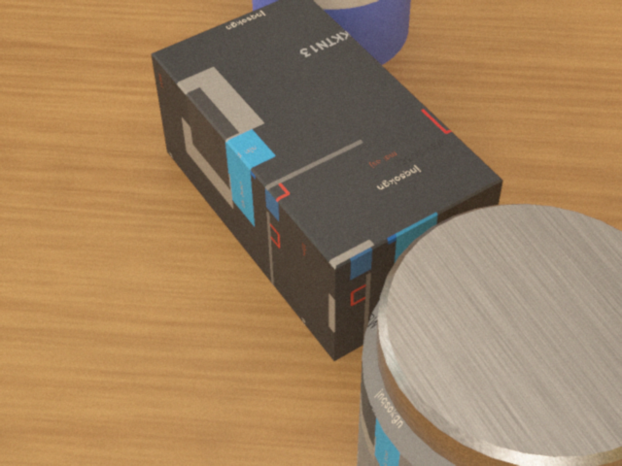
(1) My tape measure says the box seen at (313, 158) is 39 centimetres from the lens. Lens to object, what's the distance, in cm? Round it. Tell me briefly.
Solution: Based on your figure, 39 centimetres.
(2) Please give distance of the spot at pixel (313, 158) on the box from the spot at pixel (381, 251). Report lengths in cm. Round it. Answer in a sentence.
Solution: I get 5 centimetres.
